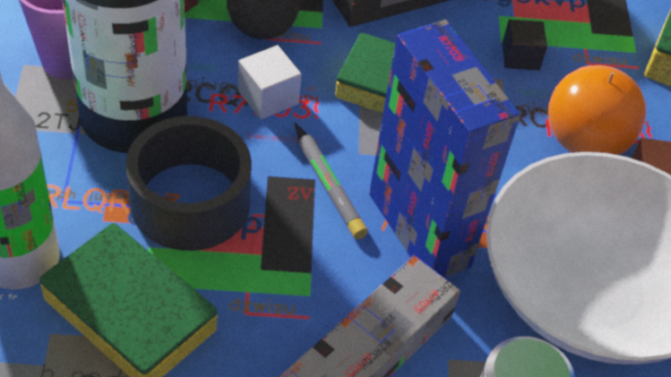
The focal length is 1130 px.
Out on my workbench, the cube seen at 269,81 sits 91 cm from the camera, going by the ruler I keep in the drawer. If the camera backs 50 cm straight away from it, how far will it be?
141 cm

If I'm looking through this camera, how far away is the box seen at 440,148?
75 cm

